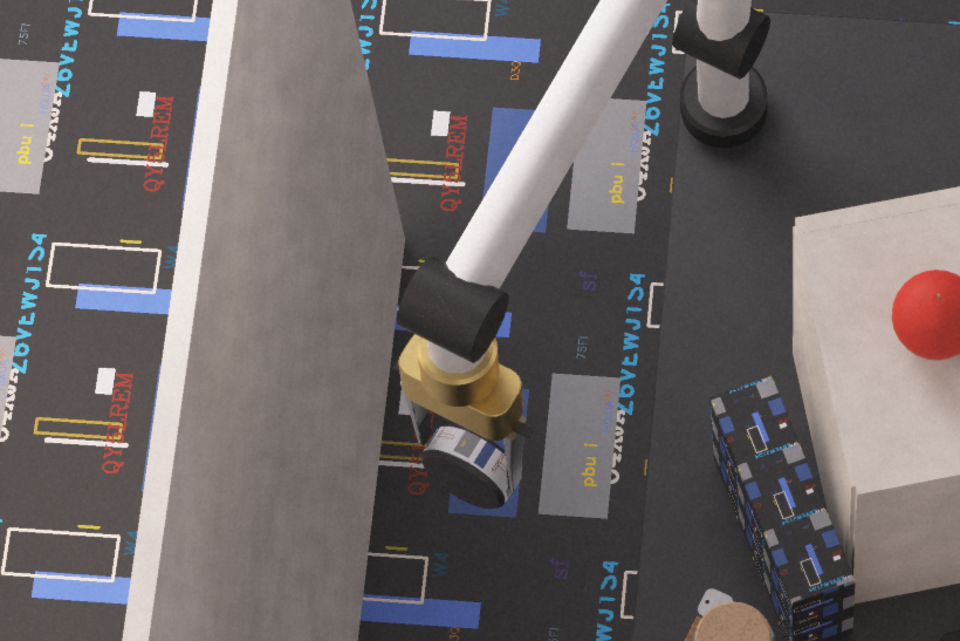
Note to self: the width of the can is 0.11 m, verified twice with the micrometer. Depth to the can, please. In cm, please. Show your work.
Real span = 11.0 cm, as given
Endpoints: (427, 445), (507, 485)
Span in the image = √((507 − 427)² + (485 − 445)²) = 89 px
Focal length ≈ 3980 px
Distance from the camera = focal length × real span ÷ span in the image = 3980 × 11.0 ÷ 89 = 491.9 cm
